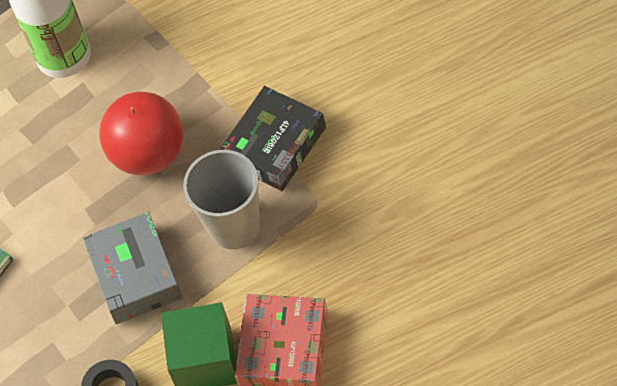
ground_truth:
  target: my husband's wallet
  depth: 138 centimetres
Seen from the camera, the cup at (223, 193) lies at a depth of 177 centimetres.
